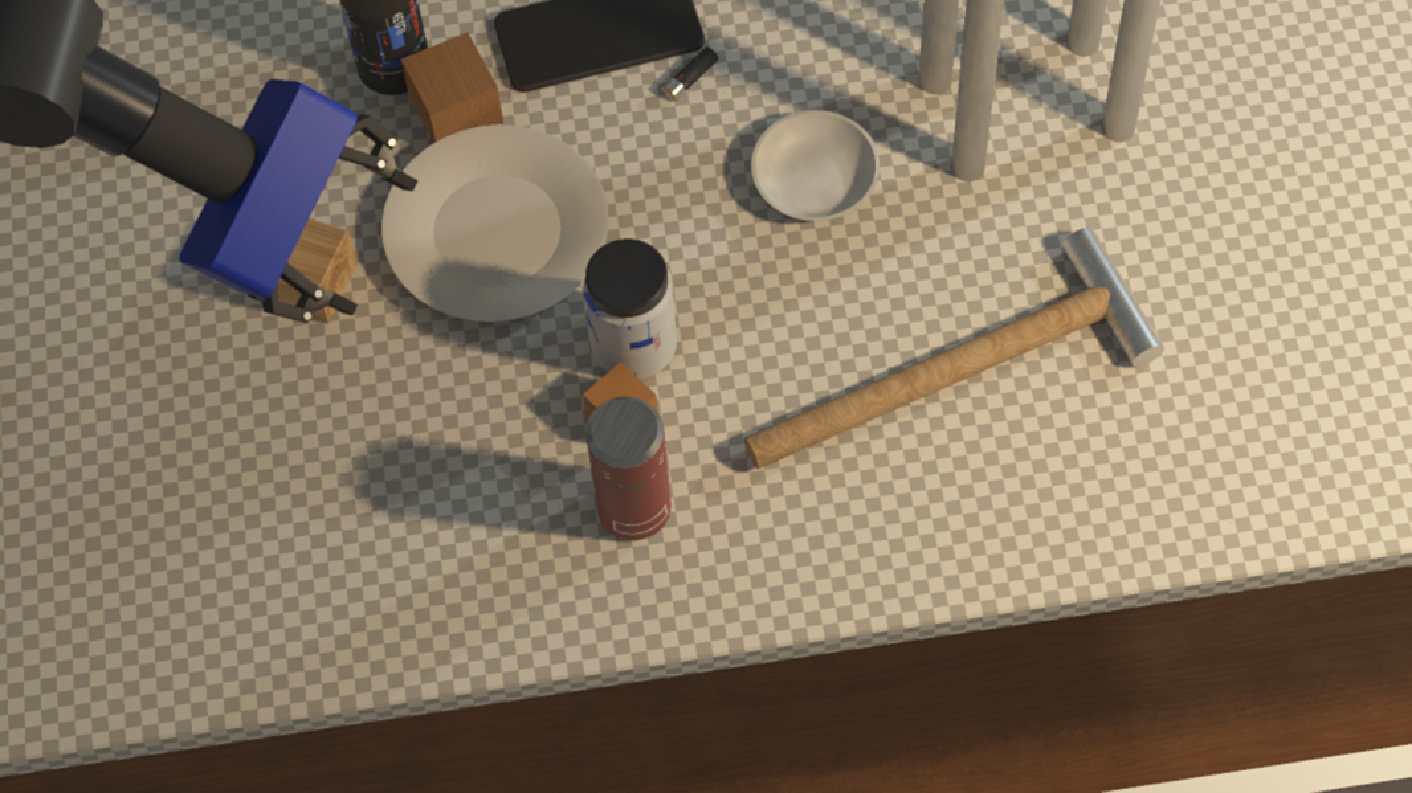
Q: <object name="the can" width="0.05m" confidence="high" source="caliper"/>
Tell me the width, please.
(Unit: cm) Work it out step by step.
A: Actual span = 5.0 cm (as stated)
So the width is 5.0 cm.
